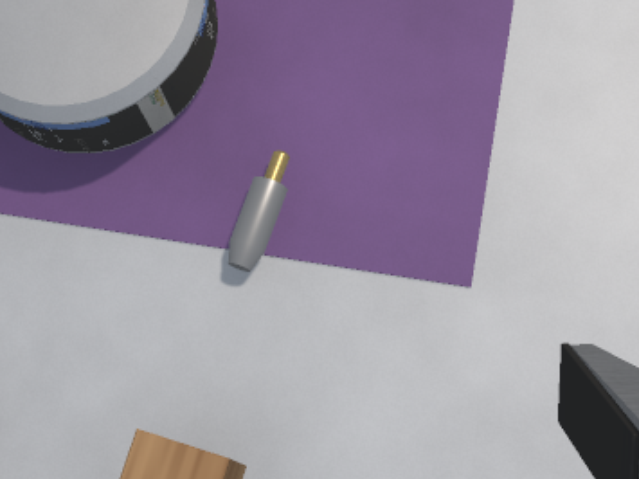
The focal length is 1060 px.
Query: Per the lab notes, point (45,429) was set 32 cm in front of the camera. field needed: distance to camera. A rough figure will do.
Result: 32 cm.
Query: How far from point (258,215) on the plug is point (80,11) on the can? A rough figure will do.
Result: 8 cm.
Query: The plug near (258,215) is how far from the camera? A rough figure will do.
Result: 32 cm.
